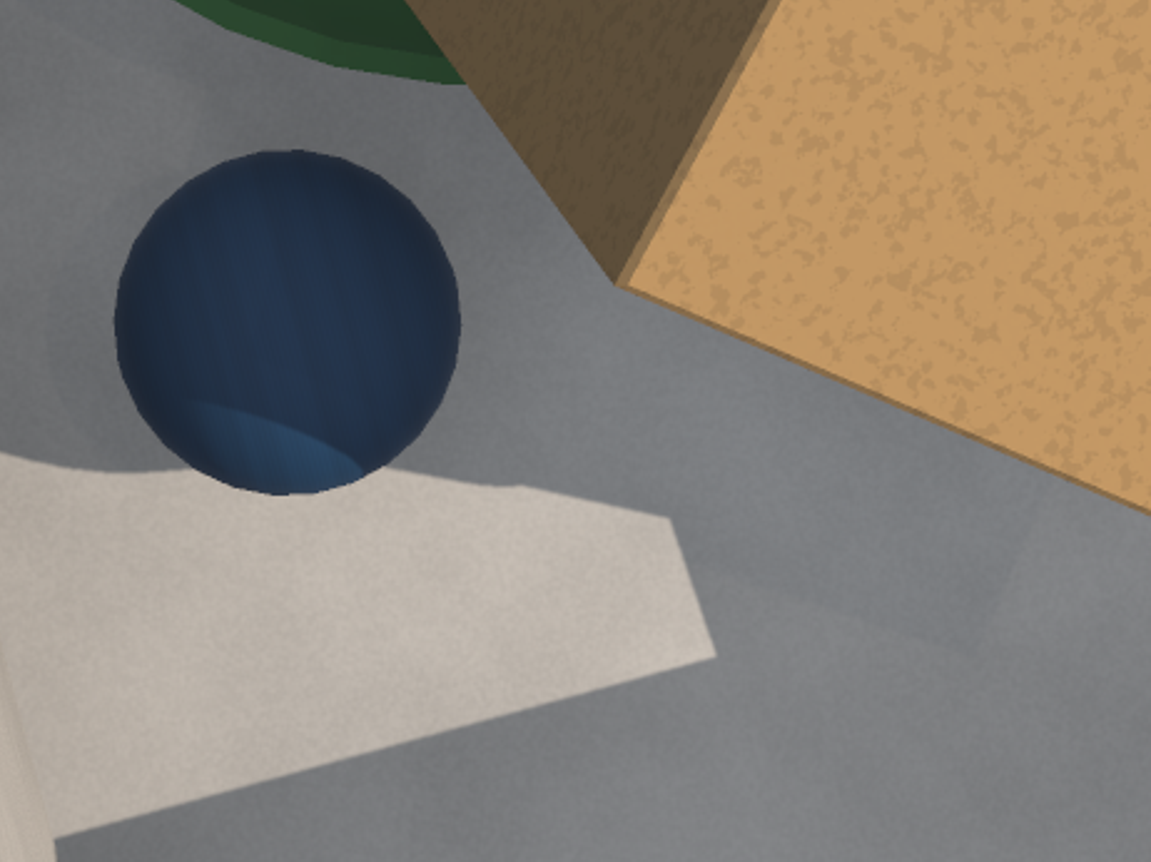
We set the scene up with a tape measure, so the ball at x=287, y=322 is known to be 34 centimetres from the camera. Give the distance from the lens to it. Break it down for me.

Distance from the camera ≈ 34.0 cm (from the question)
So the depth is 34.0 cm.
